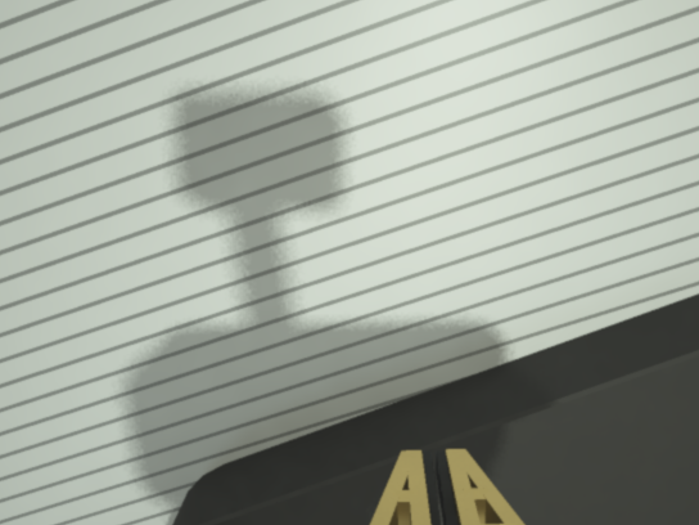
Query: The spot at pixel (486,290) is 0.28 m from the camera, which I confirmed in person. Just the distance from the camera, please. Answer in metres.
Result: The depth is 0.28 m.
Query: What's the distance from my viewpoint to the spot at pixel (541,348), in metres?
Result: Depth: 0.29 m.
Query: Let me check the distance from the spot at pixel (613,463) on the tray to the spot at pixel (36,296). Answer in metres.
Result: It comes to 0.29 m.
